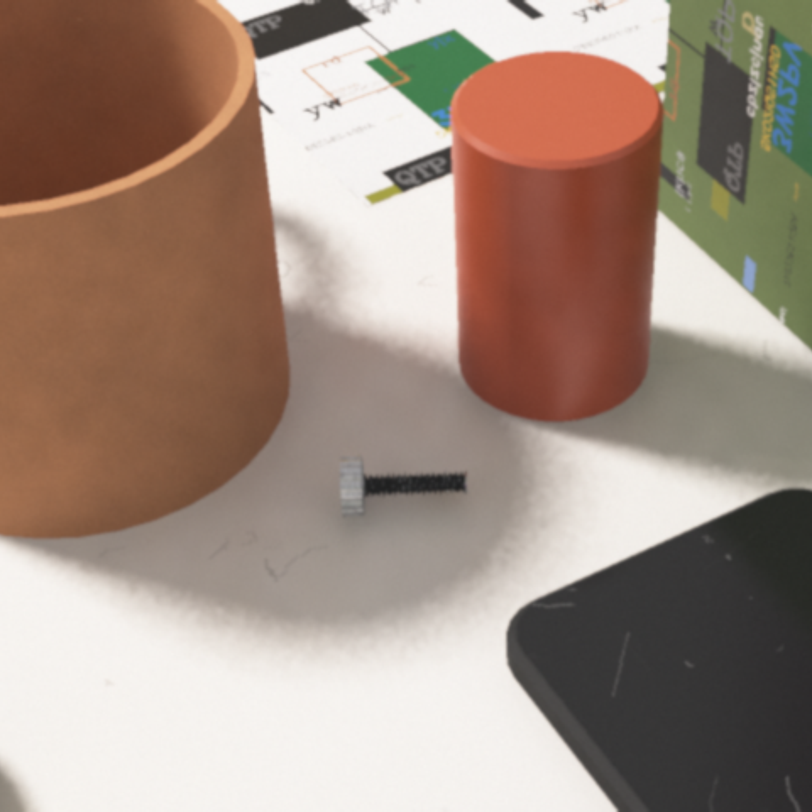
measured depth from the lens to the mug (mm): 327
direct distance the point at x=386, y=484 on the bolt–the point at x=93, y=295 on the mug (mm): 72
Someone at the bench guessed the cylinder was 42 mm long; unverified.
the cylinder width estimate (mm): 40
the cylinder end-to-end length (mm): 76
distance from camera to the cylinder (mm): 351
